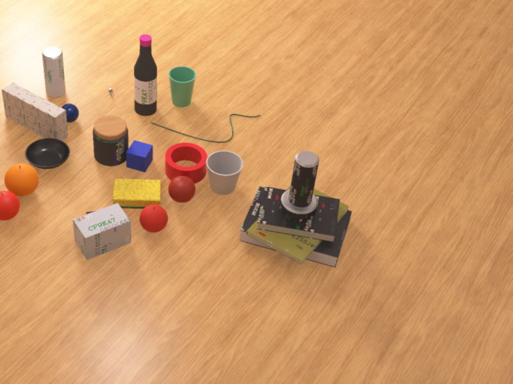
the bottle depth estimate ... 2.23 m
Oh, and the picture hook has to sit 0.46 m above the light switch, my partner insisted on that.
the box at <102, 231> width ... 0.09 m
